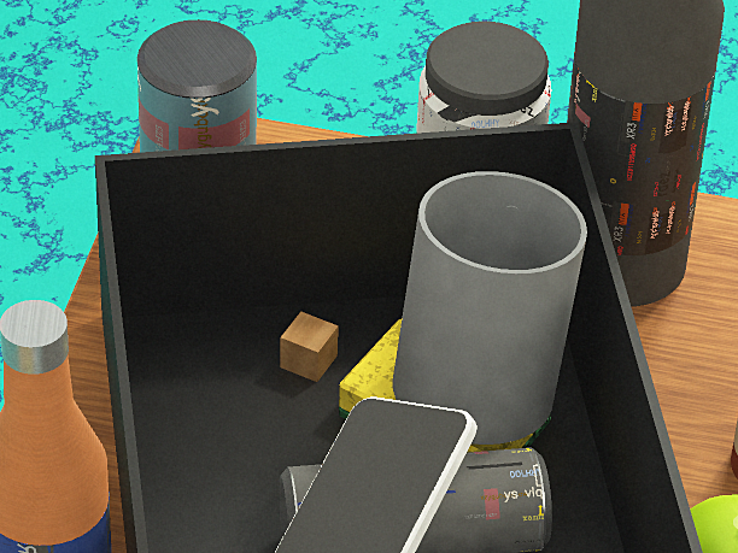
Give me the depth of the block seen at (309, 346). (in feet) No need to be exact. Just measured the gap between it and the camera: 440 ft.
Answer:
I think there's been a mix-up: it looks like 5 ft, not 440 ft.
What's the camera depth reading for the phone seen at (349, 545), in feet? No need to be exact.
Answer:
4 ft
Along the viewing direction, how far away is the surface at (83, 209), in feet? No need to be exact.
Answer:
10 ft
